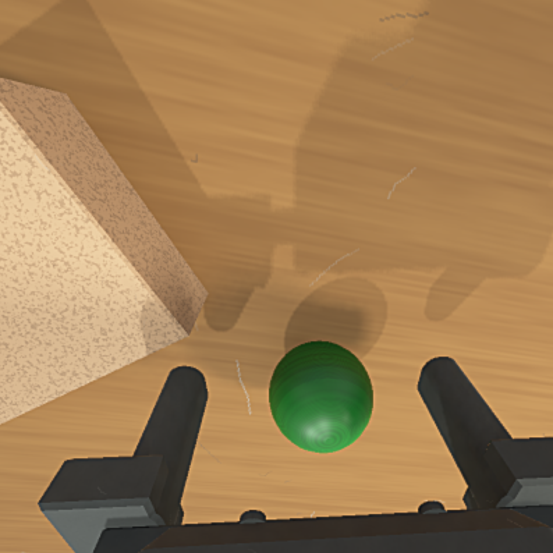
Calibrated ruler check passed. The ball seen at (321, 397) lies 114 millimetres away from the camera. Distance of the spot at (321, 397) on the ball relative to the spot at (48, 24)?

162 millimetres

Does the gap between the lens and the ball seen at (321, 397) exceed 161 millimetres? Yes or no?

no

